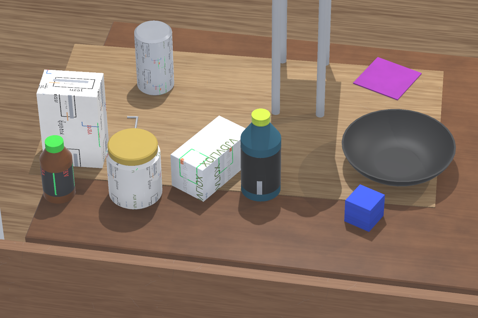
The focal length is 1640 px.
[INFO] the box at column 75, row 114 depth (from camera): 2.69 m
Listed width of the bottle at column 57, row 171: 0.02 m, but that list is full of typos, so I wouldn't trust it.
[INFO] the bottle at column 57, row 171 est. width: 0.05 m
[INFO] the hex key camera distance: 2.86 m
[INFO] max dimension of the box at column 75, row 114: 0.17 m
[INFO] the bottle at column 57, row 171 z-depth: 2.65 m
